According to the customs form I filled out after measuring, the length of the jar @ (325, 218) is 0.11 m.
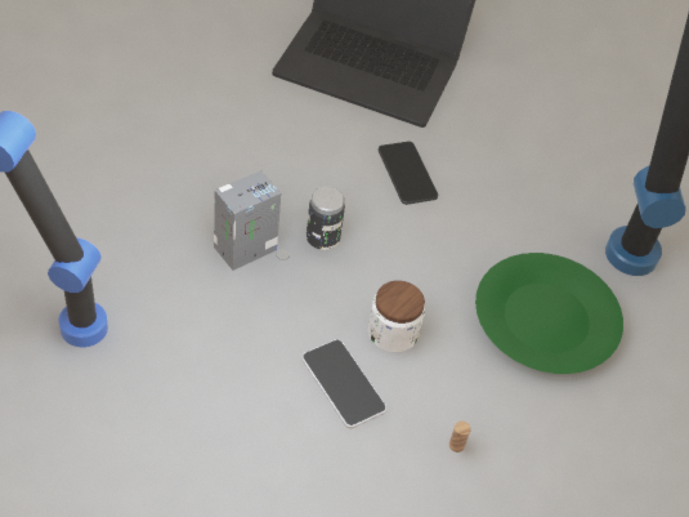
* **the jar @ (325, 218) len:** 0.11 m
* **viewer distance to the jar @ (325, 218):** 1.83 m
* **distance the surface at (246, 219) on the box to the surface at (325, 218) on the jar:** 0.14 m
